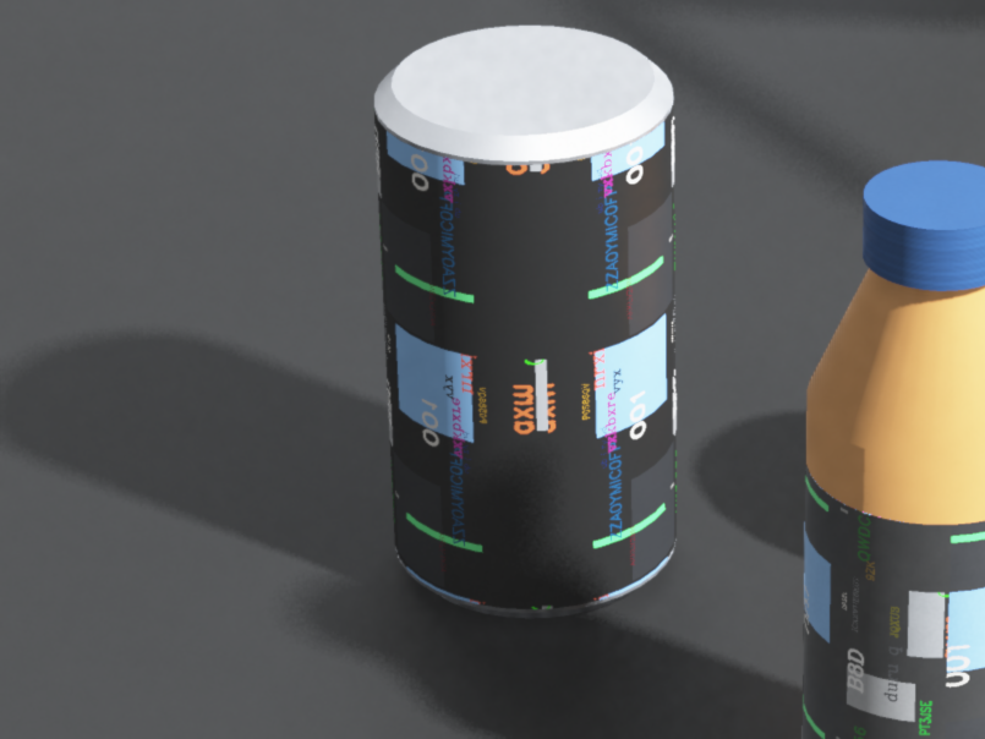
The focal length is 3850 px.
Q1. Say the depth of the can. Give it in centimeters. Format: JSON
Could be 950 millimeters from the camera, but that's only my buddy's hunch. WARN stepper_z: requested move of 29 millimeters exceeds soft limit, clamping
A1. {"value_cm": 83.7}

